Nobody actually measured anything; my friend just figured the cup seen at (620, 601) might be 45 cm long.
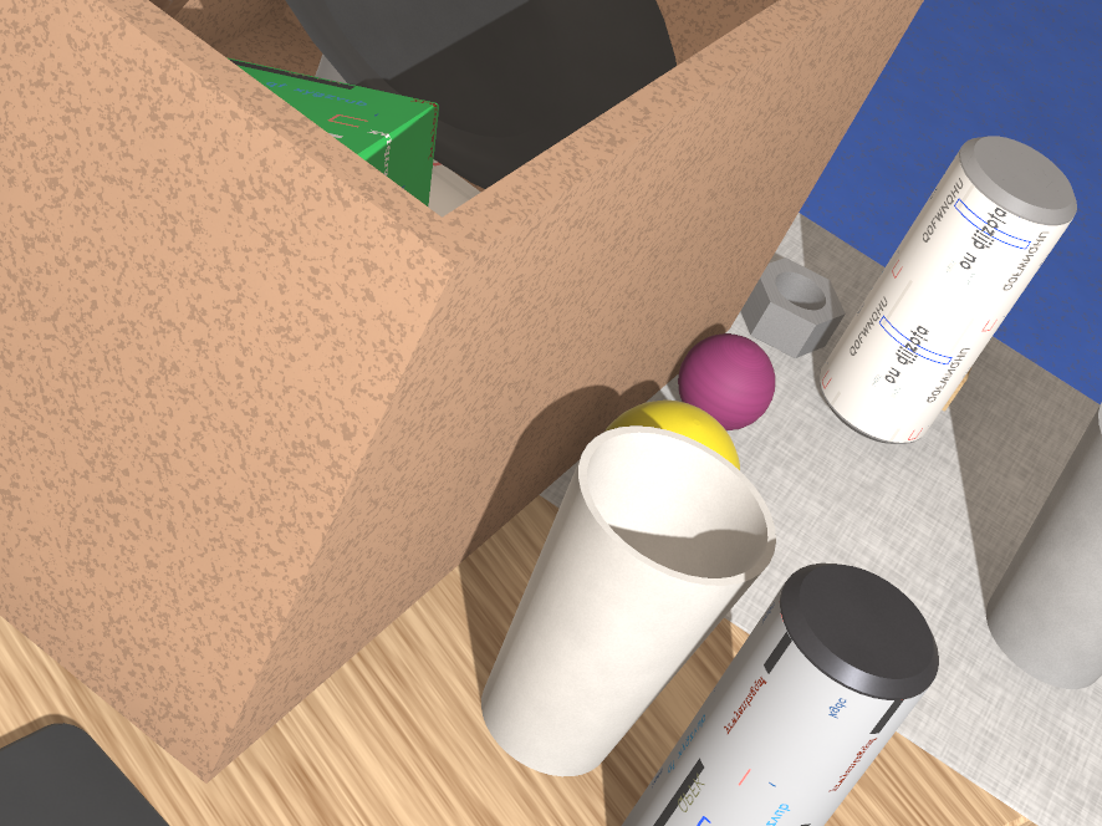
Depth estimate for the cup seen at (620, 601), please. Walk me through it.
True size ≈ 12.3 cm
Opposite edges: (488, 728), (720, 455)
Apparent size = √((720 - 488)² + (728 - 455)²) = 358 px
Focal length ≈ 2350 px
Depth = focal length · true size / apparent size = 2350 · 12.3 / 358 = 80.7 cm
